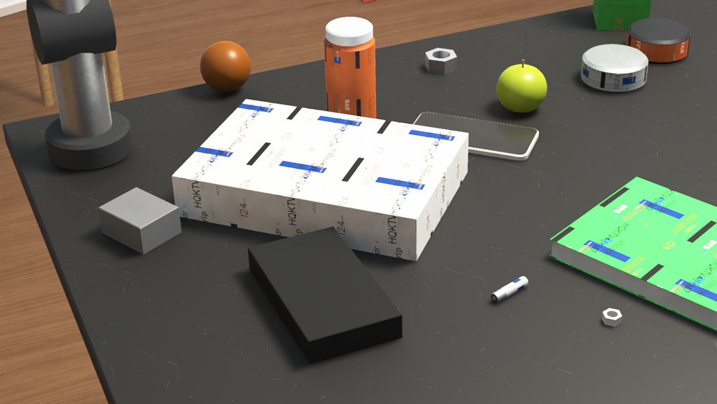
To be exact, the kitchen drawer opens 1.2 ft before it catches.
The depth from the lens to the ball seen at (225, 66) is 5.2 ft.
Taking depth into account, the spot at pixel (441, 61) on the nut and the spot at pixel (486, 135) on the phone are 0.6 ft apart.
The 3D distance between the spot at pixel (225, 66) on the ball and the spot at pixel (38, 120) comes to 0.8 ft.
